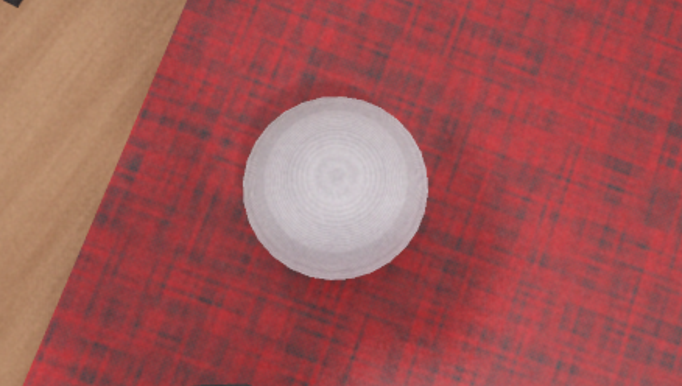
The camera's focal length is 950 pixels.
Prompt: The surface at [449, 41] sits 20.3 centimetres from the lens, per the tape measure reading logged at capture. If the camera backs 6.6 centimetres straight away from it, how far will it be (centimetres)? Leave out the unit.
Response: 26.9

